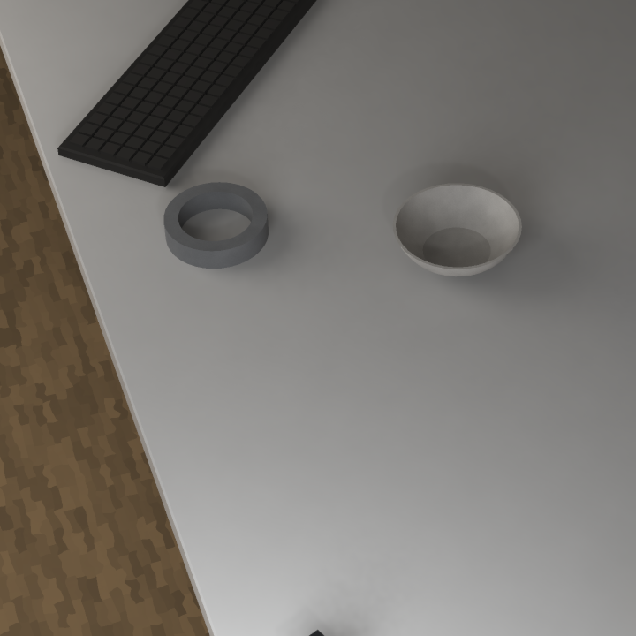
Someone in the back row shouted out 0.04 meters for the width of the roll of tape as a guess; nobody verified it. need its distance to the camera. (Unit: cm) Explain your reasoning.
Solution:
Actual span ≈ 10.5 cm
Opposite edges: (164, 225), (268, 225)
Span in the image = 268 - 164 = 104 px
Focal length ≈ 2030 px
Depth = focal length * actual span / span in the image = 2030 * 10.5 / 104 = 205.0 cm
